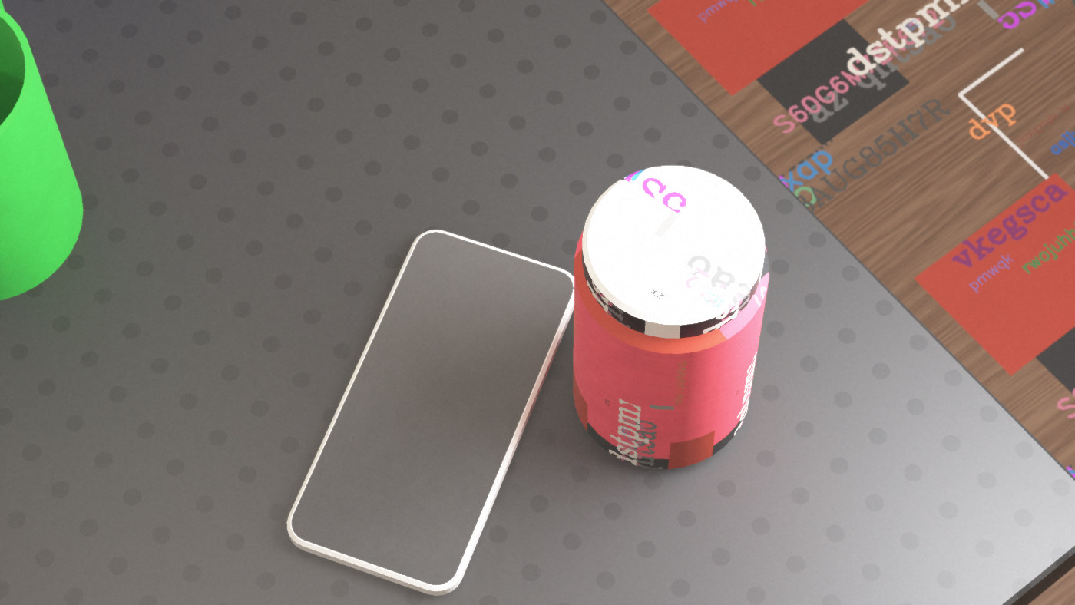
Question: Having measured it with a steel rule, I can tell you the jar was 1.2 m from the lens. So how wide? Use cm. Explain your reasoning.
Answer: Distance = 120.0 cm (from the question)
Edge pixels: (573, 316), (761, 318)
Size in the image = √((761 - 573)² + (318 - 316)²) = 188 px
Focal length ≈ 2390 px
Physical size = distance · size in the image / focal length = 120.0 · 188 / 2390 = 9.4 cm
